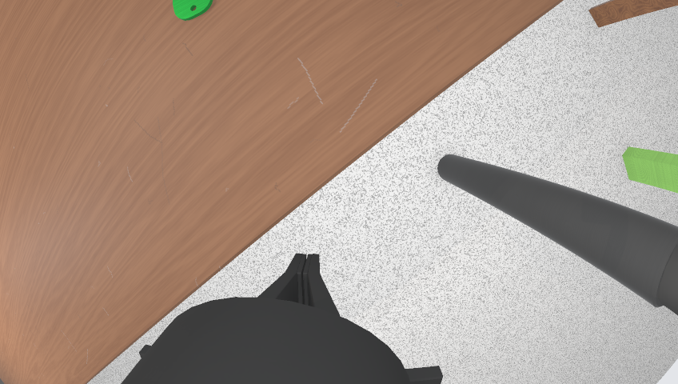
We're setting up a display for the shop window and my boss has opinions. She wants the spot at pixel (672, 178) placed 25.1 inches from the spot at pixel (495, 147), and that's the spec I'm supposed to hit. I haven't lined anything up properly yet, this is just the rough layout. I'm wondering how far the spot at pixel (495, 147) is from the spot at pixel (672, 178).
Roughly 33.1 inches.
